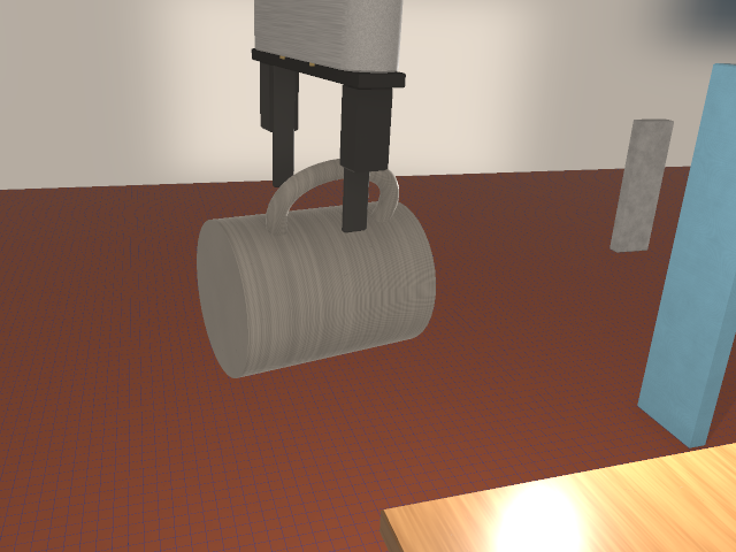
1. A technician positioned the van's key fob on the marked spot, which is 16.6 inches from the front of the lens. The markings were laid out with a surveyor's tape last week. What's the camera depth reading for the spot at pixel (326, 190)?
It's roughly 179.3 inches from the lens.
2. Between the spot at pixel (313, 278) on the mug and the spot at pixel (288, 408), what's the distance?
Just about 72.2 inches.
